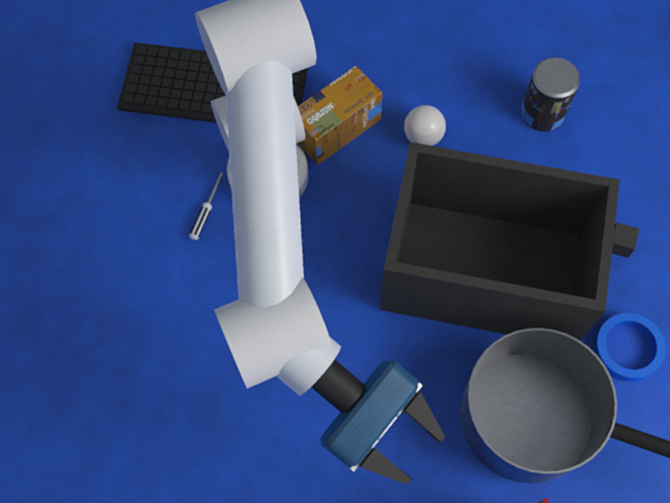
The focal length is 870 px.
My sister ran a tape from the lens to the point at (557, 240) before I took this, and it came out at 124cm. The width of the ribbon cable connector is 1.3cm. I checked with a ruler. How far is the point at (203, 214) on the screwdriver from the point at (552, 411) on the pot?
56cm.
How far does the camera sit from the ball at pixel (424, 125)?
125cm.
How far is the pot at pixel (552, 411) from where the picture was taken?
114cm.
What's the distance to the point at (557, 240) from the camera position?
124cm.
